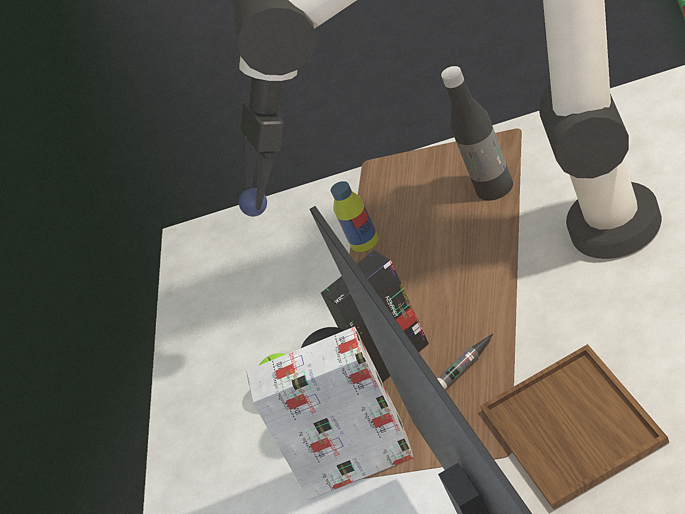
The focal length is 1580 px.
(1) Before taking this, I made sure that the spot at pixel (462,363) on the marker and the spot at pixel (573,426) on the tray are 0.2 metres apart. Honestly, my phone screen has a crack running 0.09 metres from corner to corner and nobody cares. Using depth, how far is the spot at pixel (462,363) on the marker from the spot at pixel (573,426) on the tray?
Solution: 0.2 metres
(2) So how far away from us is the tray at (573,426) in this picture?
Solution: 2.02 metres
